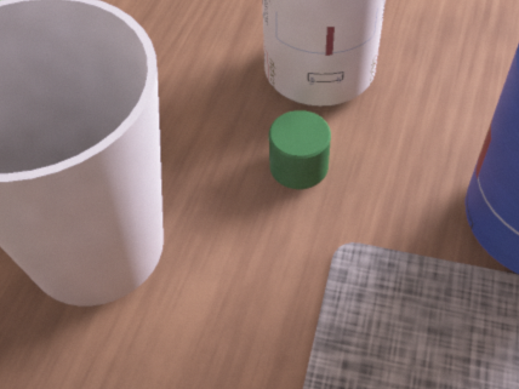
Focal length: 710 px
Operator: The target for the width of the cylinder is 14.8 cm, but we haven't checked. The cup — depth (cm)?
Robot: 29.6 cm
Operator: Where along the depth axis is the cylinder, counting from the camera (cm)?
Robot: 32.4 cm
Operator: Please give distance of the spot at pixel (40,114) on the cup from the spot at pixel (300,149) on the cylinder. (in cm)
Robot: 11.3 cm
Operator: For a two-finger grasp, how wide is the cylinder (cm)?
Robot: 2.7 cm
